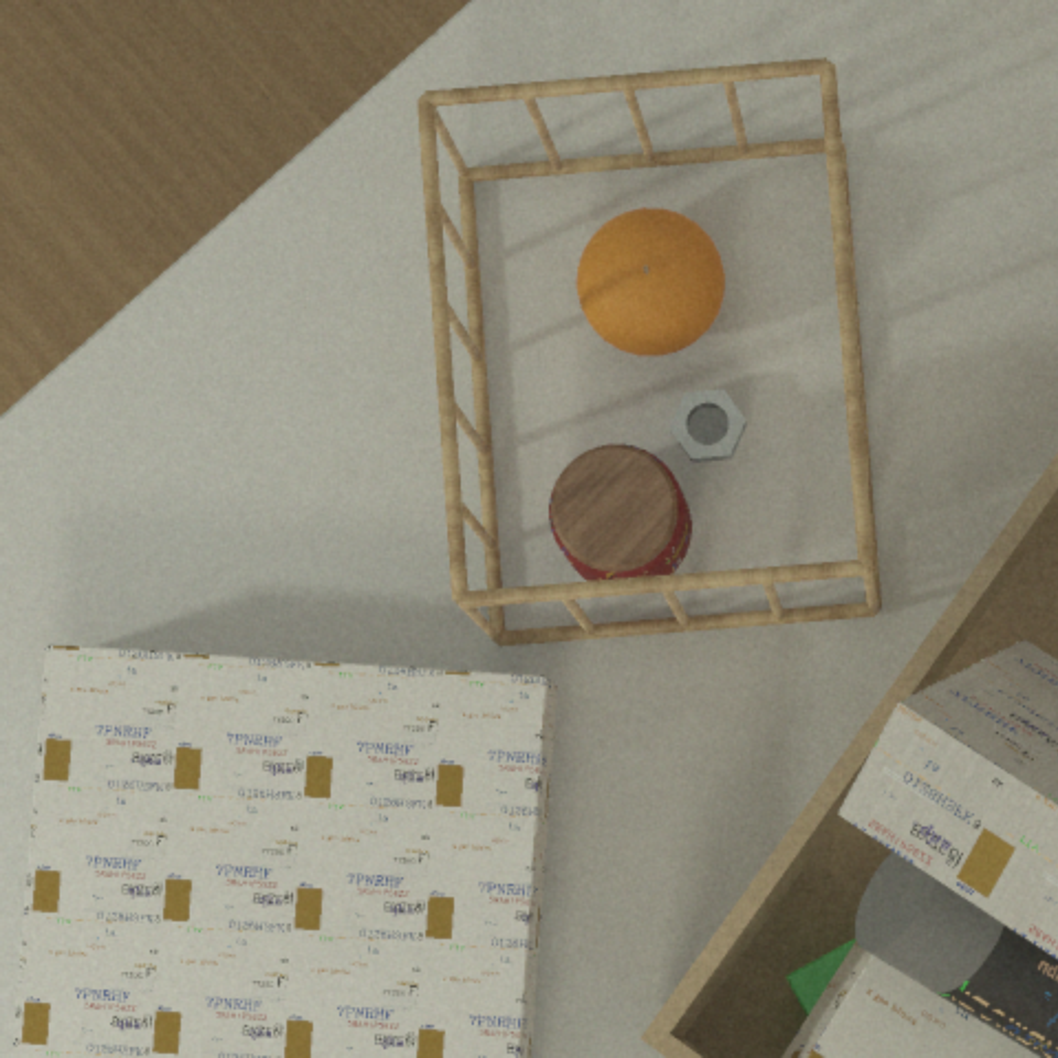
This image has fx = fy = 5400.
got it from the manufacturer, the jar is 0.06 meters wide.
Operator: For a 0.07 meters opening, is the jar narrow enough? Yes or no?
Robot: Yes.
